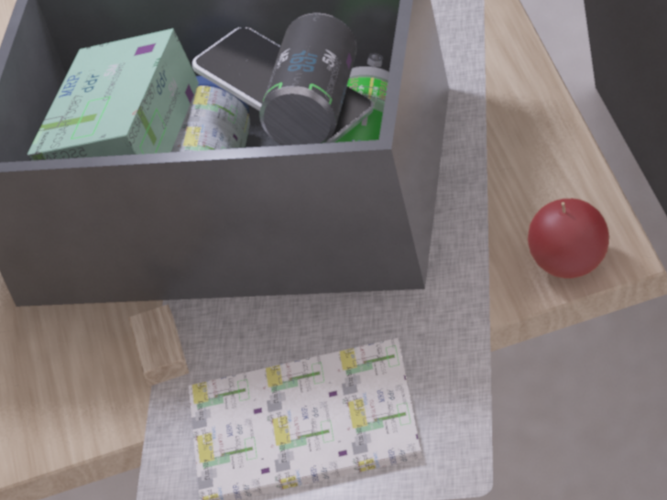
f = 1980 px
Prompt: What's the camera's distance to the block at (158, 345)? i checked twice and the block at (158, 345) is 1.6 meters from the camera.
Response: 1.6 meters

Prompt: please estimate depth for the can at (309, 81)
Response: 1.56 meters

